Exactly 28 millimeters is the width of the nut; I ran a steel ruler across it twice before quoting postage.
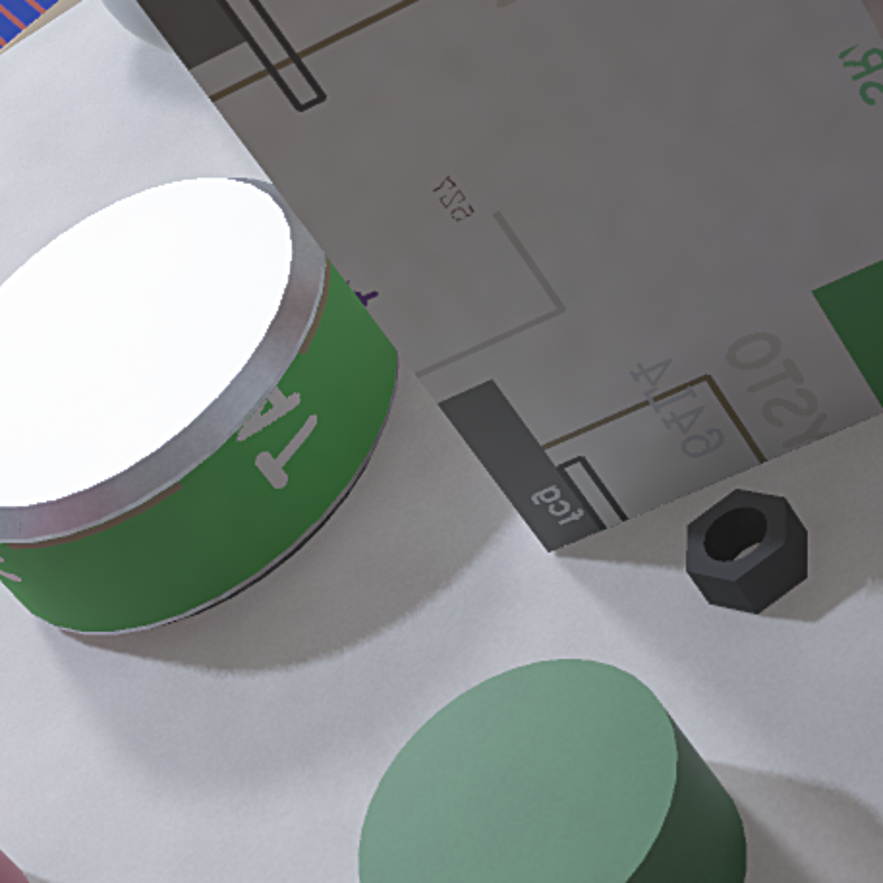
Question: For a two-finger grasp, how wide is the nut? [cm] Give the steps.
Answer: Real span = 2.8 cm, as given
There's nothing to calculate: the width is 2.8 cm.
